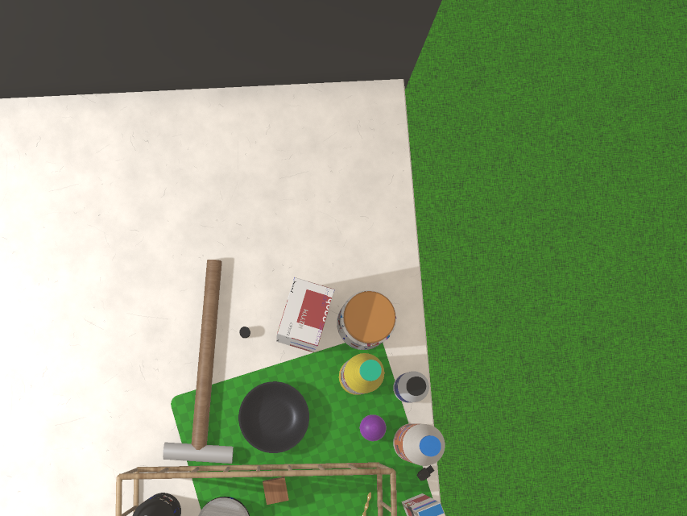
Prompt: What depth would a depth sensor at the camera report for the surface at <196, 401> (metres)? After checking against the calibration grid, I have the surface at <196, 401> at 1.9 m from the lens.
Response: 1.9 meters

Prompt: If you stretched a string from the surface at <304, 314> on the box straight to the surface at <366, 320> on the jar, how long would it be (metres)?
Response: 0.13 meters

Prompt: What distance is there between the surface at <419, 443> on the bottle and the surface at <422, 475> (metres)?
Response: 0.21 meters

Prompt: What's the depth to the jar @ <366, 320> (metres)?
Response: 1.83 meters

